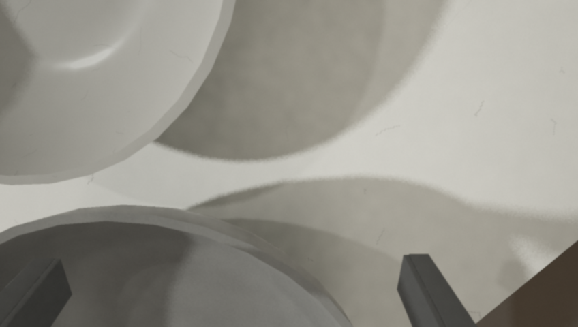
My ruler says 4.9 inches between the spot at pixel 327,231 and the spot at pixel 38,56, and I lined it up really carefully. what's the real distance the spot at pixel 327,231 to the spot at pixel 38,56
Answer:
4.9 inches
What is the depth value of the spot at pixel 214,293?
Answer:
6.3 inches
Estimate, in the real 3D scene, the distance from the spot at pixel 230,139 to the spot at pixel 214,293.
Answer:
2.8 inches
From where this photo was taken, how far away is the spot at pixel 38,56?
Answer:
4.9 inches
